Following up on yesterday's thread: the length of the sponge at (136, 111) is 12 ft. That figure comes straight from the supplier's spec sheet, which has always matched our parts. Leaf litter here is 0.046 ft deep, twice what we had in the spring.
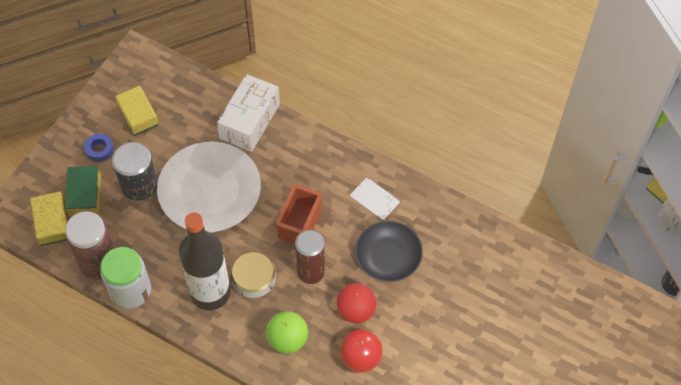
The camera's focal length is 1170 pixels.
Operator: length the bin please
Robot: 0.4 ft
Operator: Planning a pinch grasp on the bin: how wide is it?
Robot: 0.2 ft
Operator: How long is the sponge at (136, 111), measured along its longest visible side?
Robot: Roughly 0.3 ft. The 12 ft figure must have the wrong number or unit.
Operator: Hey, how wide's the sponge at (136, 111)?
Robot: 0.2 ft
